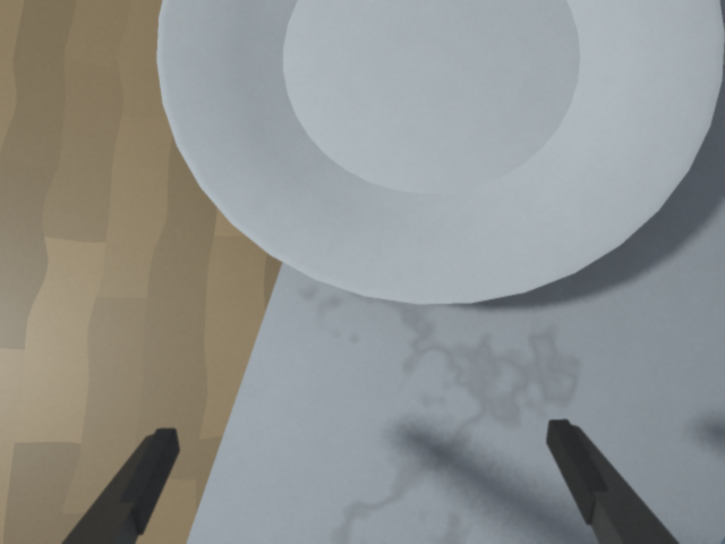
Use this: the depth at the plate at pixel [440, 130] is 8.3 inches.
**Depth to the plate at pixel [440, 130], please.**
8.3 inches

